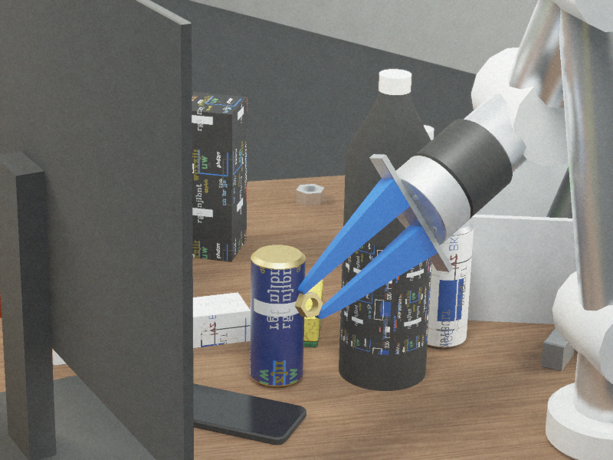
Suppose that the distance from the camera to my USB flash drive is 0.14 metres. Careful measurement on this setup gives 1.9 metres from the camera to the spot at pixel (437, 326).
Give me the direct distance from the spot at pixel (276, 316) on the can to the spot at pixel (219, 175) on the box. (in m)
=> 0.4 metres.
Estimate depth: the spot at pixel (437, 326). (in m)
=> 1.9 metres.
